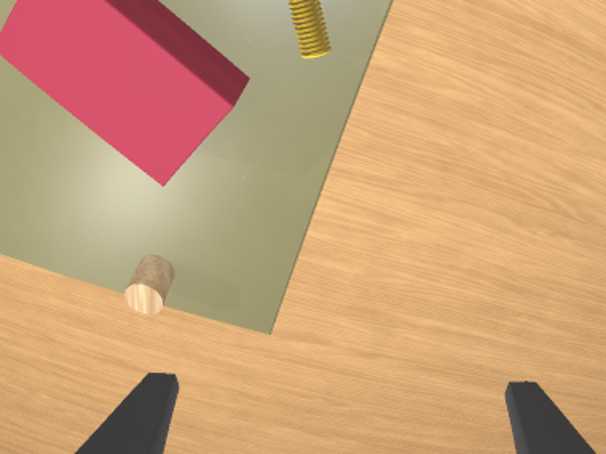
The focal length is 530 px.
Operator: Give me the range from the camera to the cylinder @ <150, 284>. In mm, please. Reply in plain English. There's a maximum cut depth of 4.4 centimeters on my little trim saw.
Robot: 411 mm from the camera.
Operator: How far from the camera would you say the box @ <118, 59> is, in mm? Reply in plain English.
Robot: It's roughly 288 mm from the lens.
